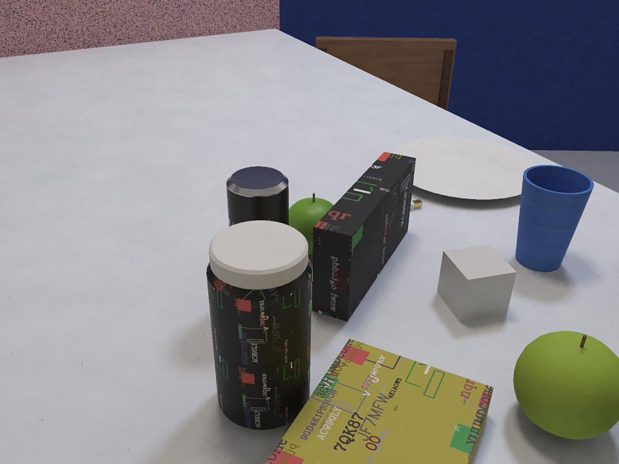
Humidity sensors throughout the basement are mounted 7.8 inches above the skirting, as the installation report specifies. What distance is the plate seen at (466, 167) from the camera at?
33.2 inches
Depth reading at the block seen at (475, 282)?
21.2 inches
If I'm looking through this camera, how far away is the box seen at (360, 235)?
20.9 inches
